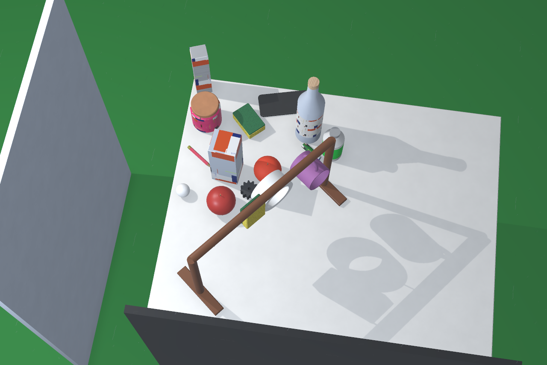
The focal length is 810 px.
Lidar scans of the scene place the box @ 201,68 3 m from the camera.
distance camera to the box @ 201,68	3 m
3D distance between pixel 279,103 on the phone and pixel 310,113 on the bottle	0.31 m
